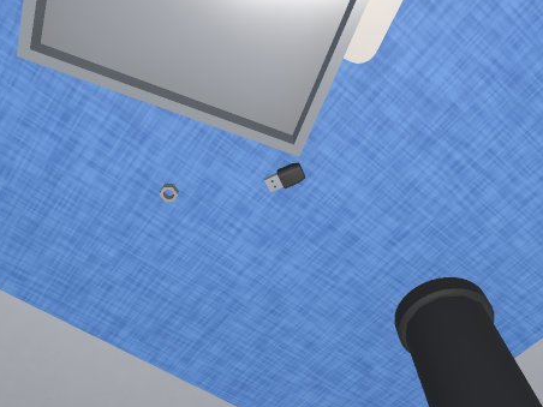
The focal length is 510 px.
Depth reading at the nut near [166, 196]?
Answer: about 41.3 centimetres
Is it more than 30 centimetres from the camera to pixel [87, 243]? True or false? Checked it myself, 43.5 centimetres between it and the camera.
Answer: true
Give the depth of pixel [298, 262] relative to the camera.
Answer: about 45 centimetres
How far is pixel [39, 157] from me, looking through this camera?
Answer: about 39.7 centimetres
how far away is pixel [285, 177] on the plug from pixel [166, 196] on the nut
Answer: about 9.8 centimetres
